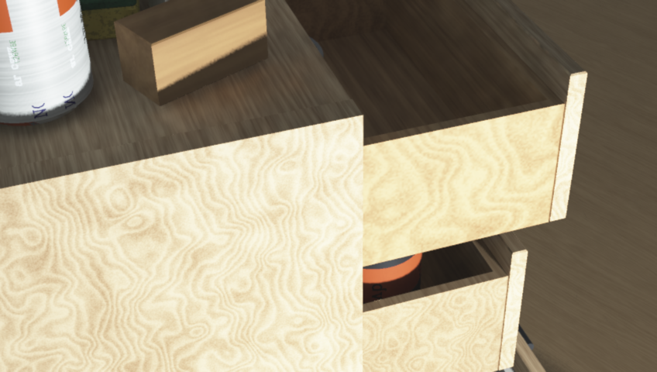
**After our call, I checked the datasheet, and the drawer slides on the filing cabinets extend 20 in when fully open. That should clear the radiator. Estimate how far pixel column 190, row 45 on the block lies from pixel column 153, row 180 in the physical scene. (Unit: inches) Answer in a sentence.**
Pixel column 190, row 45 on the block and pixel column 153, row 180 are 3 in apart.

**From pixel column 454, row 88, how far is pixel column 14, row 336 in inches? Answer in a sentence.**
The 3D distance between pixel column 454, row 88 and pixel column 14, row 336 comes to 15 in.

